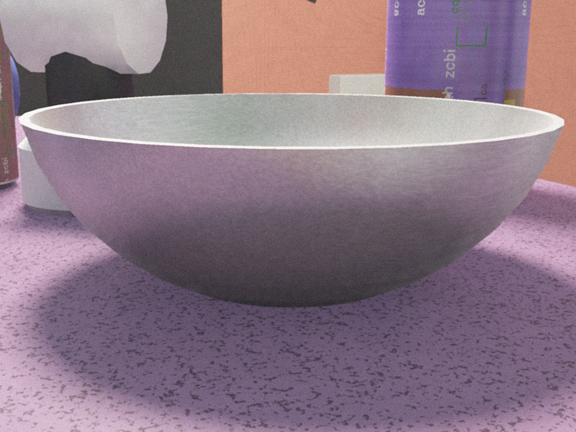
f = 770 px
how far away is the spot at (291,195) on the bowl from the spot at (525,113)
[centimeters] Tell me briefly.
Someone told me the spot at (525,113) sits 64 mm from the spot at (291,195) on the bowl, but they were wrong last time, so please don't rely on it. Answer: Just about 13.2 centimetres.
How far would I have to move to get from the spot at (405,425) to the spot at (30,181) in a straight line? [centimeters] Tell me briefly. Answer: Approximately 25.4 centimetres.
